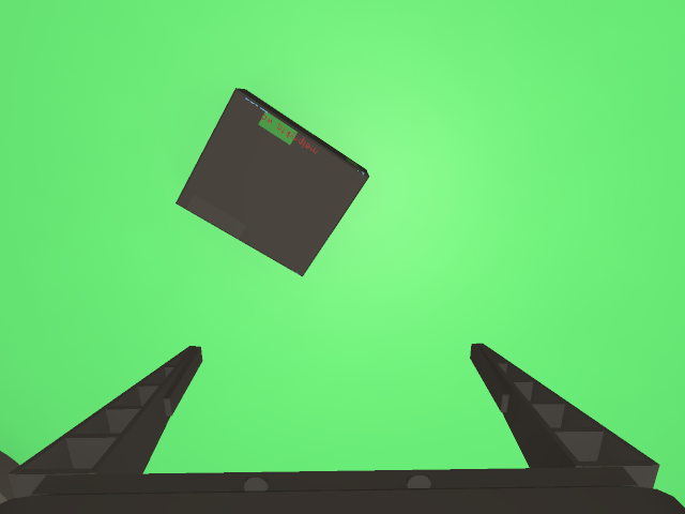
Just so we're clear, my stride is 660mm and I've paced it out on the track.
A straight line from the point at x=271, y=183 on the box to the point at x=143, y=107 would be 65mm long.
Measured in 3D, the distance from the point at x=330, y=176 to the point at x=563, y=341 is 153mm.
